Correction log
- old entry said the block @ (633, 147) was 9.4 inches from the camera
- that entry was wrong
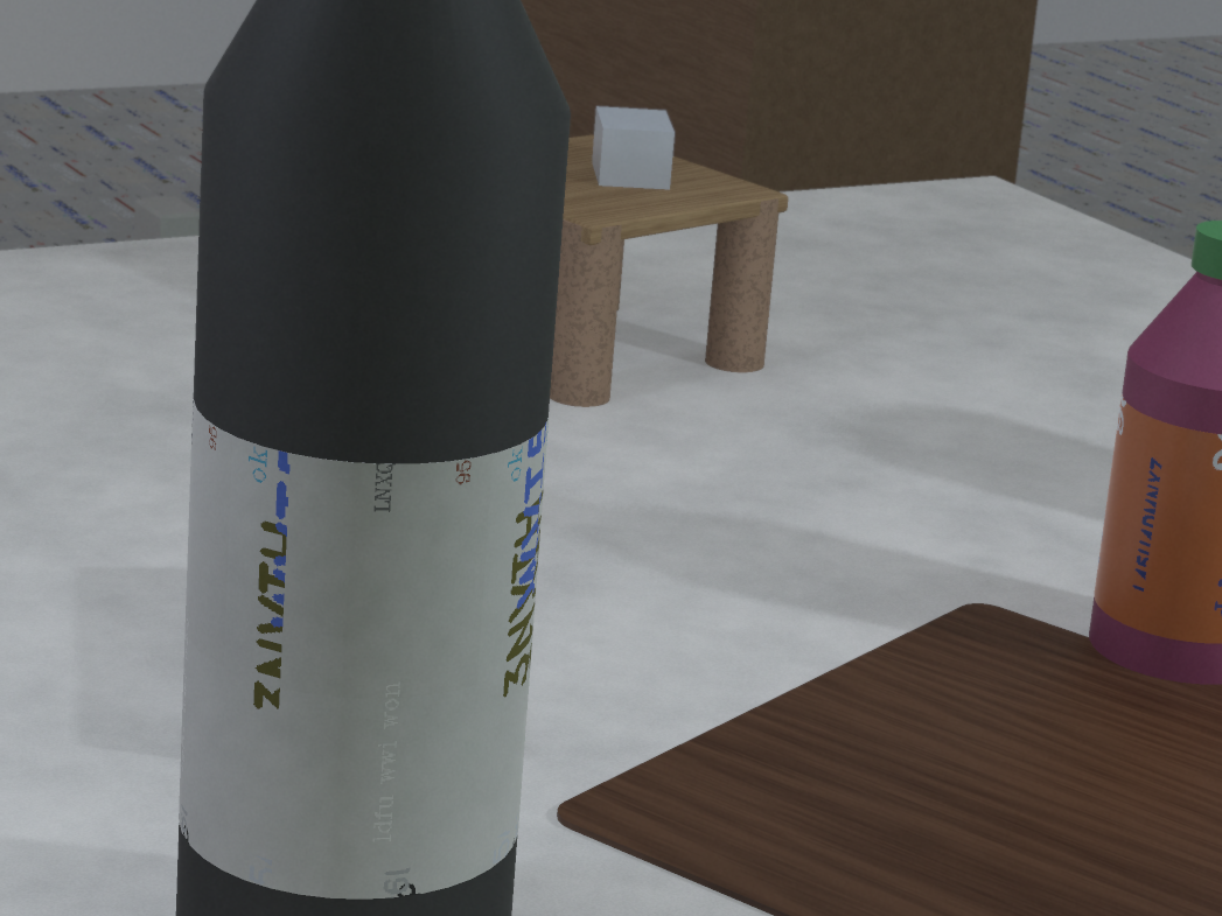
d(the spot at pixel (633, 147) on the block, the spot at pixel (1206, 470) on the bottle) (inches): 14.4
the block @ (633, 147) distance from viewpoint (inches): 50.6
